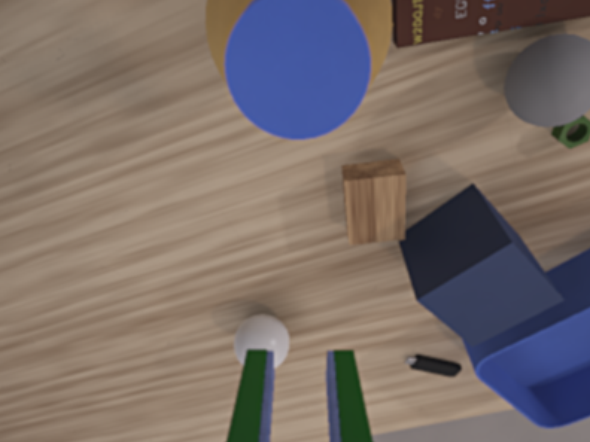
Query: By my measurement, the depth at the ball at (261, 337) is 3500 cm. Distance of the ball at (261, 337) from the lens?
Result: About 27.9 cm, going by the photo. Is 3500 cm a typo?
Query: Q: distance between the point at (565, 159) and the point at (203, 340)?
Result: 27.7 cm
